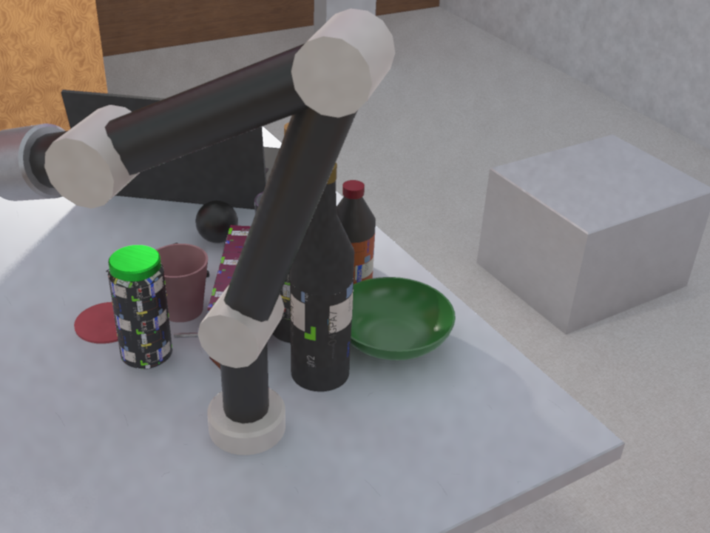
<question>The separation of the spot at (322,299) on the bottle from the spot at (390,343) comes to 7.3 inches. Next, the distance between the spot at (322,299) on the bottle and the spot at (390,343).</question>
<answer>7.3 inches</answer>
